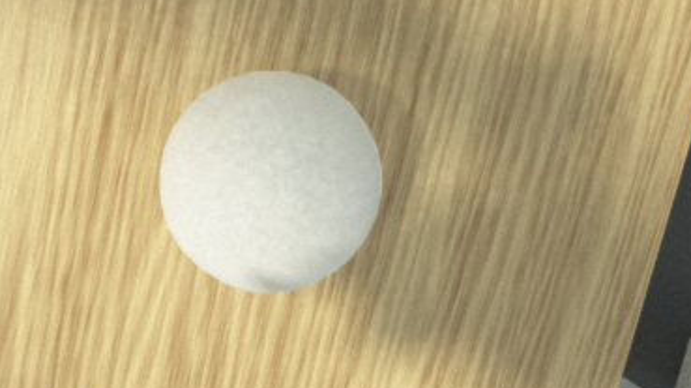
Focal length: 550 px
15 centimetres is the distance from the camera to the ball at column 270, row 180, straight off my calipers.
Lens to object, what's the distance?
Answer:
15 centimetres
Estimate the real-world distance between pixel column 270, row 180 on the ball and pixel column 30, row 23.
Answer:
roughly 11.2 centimetres
